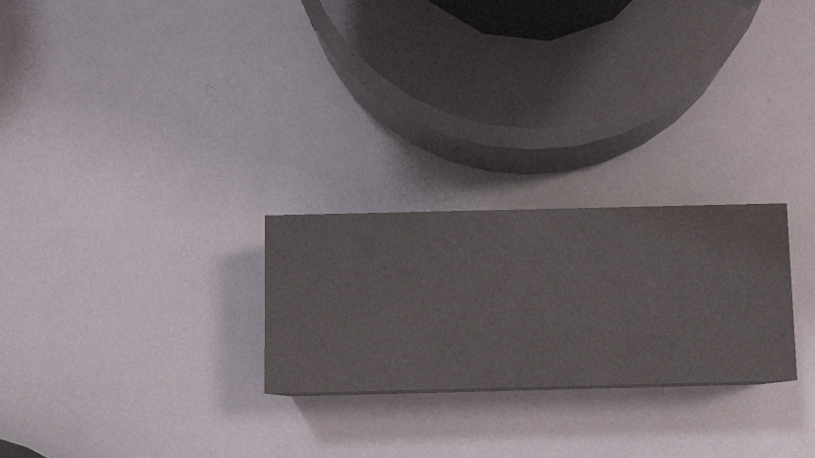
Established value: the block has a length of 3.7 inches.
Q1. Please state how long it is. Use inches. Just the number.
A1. 3.7

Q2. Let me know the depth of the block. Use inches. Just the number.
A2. 7.5

